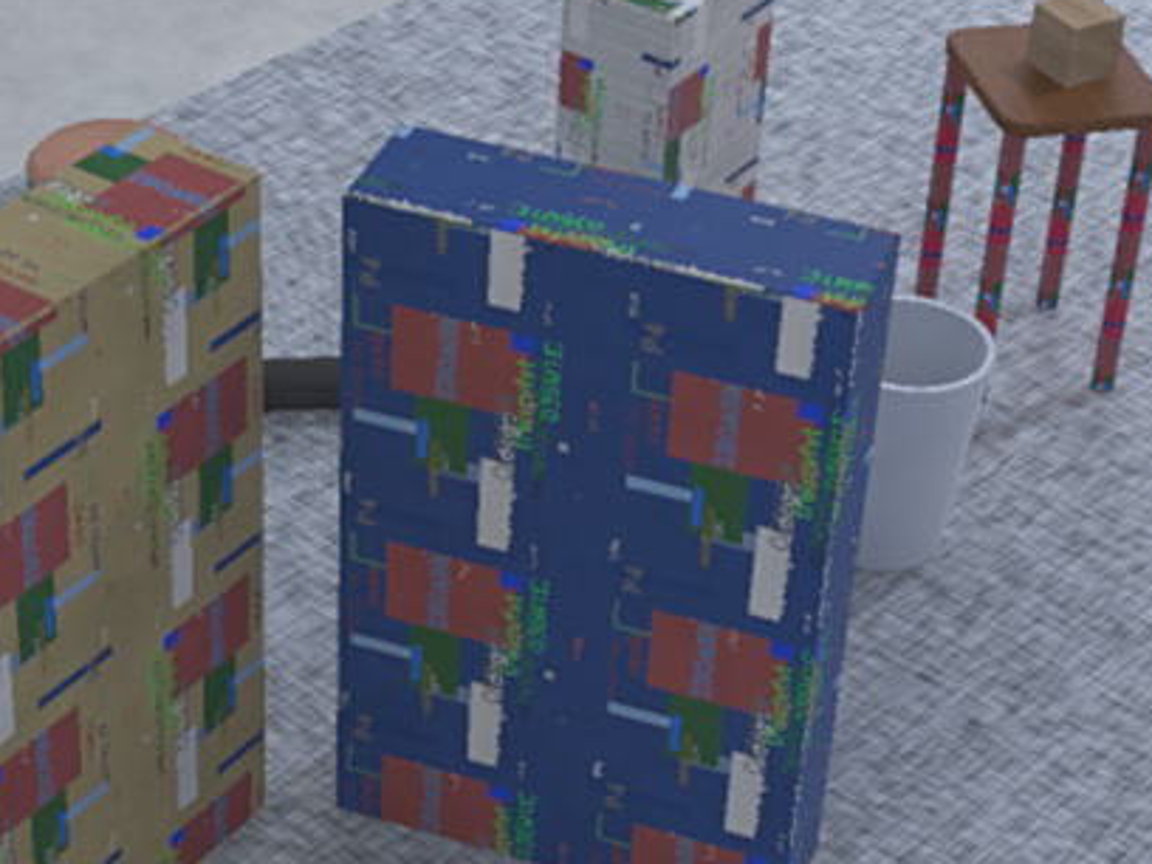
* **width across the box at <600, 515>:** 19 centimeters
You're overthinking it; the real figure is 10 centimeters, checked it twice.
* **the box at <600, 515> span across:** 10 centimeters
